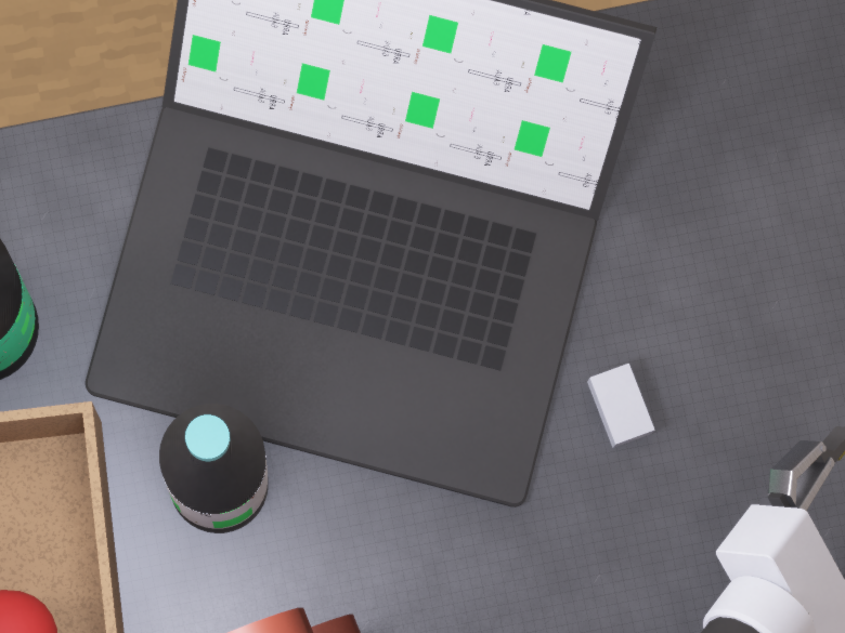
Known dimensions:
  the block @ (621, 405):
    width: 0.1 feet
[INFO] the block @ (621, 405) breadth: 0.1 feet.
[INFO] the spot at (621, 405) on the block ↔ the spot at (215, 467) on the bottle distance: 1.1 feet.
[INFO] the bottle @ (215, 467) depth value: 6.8 feet.
